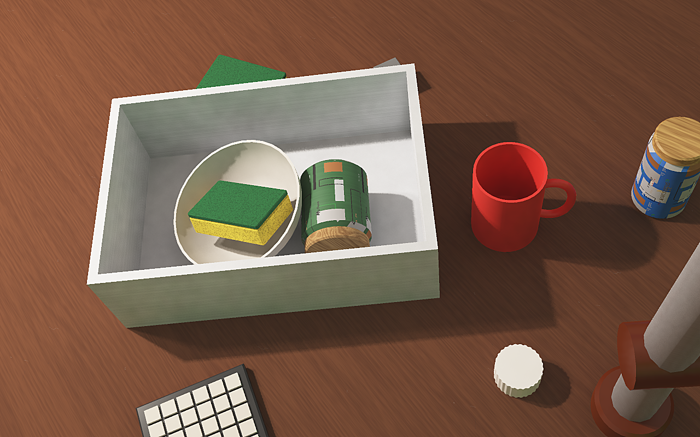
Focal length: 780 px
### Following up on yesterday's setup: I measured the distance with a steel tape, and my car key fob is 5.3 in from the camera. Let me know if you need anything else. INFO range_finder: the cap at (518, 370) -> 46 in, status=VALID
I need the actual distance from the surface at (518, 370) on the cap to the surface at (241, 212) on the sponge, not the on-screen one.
19.9 in

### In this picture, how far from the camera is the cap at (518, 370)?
46 in

